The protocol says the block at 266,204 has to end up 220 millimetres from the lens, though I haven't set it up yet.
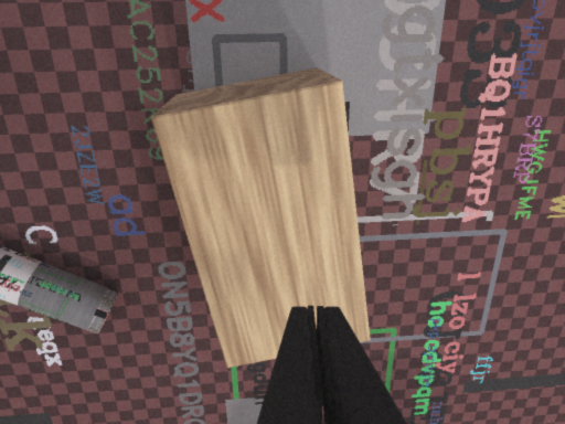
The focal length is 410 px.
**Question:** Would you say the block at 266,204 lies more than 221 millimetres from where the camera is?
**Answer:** no

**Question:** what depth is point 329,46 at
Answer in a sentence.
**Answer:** The depth is 167 millimetres.

